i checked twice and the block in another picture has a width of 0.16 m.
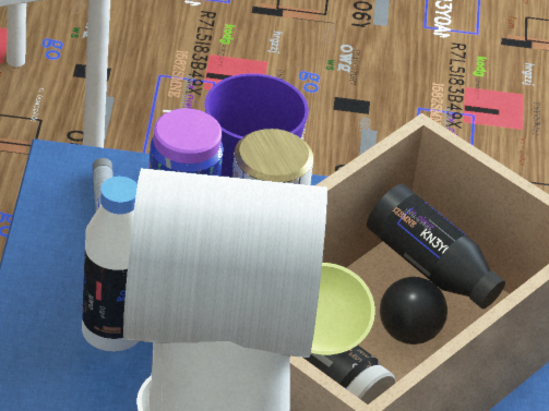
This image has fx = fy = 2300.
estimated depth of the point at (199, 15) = 3.6 m
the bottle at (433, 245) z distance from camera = 1.89 m
